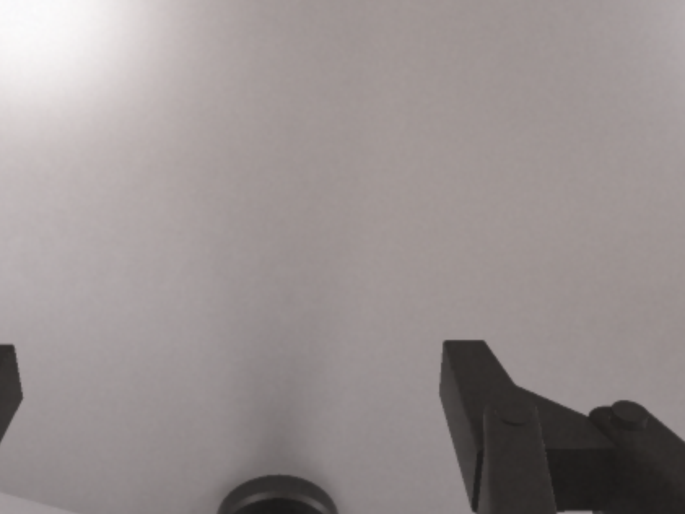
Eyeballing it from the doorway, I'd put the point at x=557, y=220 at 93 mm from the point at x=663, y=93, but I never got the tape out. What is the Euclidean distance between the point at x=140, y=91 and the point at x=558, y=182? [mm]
255 mm.
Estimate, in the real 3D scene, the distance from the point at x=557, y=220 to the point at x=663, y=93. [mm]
96 mm.
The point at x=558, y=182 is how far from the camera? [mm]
502 mm.
